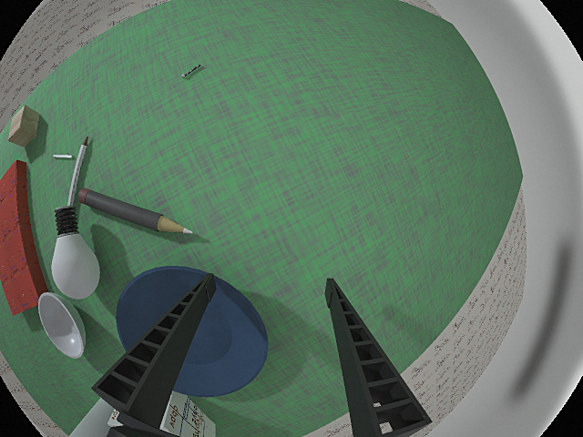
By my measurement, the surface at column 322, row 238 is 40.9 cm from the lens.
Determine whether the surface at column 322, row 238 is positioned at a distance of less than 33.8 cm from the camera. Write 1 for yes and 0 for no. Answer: 0
